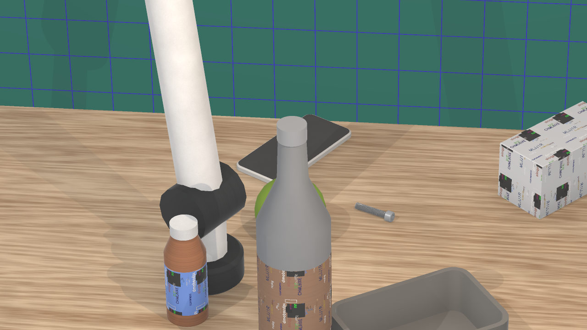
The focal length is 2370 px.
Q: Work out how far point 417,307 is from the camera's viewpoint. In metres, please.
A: ~2.54 m
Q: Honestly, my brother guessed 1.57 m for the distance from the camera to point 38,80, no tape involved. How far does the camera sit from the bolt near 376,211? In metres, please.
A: ~2.71 m
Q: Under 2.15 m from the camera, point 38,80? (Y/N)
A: N
